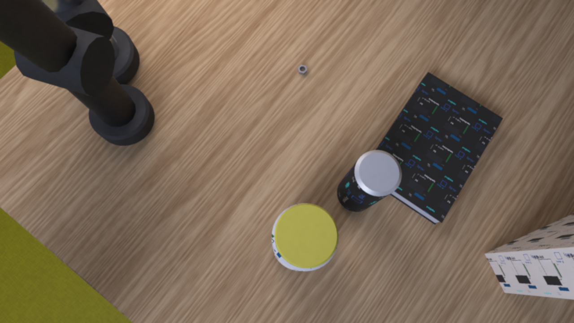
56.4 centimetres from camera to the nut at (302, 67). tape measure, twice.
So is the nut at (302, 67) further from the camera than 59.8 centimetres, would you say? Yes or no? no
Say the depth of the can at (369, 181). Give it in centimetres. about 40.4 centimetres
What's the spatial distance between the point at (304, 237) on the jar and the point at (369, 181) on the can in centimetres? about 8.5 centimetres
